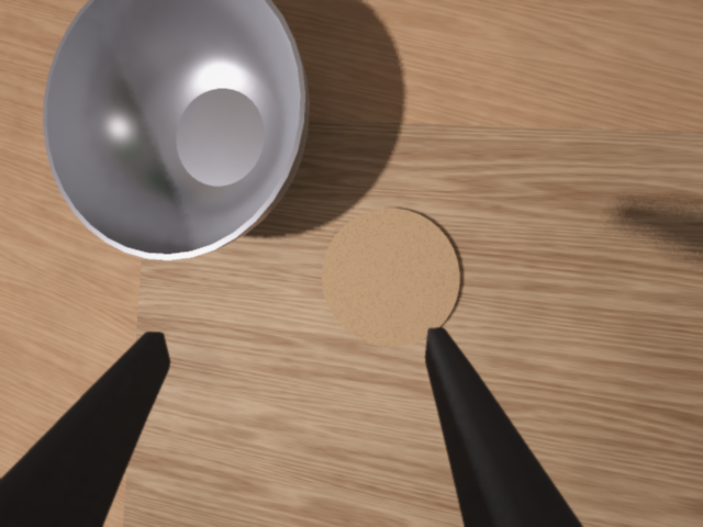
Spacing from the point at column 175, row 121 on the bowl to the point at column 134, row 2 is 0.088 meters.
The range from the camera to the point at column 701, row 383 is 0.297 meters.
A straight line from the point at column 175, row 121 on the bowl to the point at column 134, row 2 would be 0.088 meters long.
